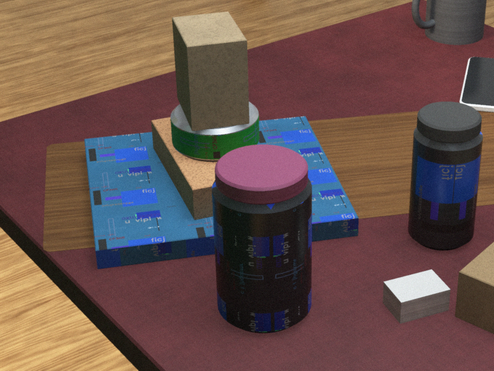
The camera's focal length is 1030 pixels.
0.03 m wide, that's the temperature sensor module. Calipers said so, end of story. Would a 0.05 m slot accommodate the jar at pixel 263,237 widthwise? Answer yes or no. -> No.
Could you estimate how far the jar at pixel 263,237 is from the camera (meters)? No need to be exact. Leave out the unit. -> 0.79
